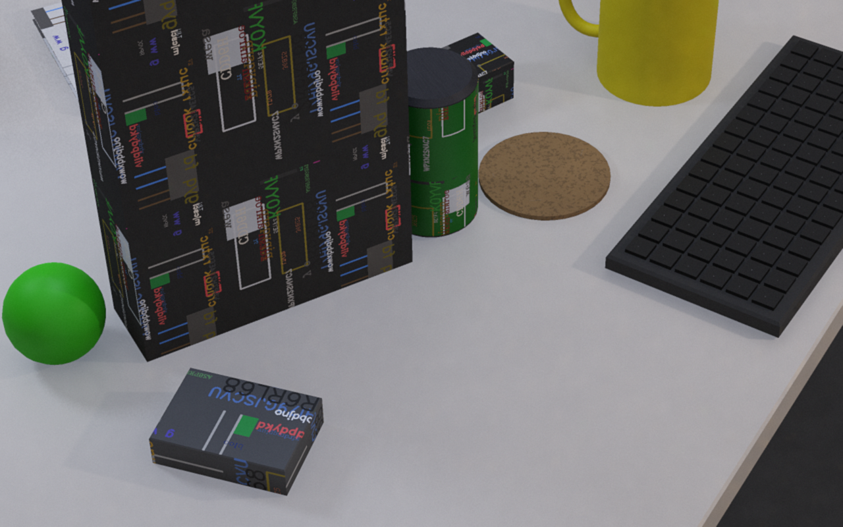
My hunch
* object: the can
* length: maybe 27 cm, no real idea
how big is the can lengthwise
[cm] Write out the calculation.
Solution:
Depth ≈ 134.9 cm
Edges: (441, 48), (447, 234)
Size in the image = √((447 − 441)² + (234 − 48)²) = 186 px
Focal length ≈ 1960 px
Physical size = depth × size in the image / focal length = 134.9 × 186 / 1960 = 12.8 cm
